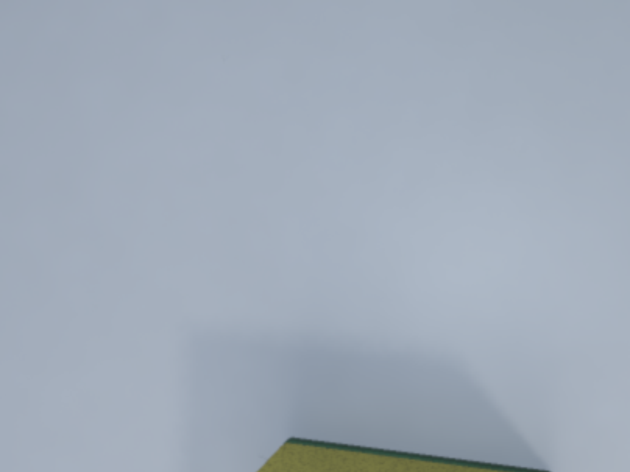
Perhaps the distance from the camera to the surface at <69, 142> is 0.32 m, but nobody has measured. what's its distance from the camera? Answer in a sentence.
I'd estimate 0.283 m.
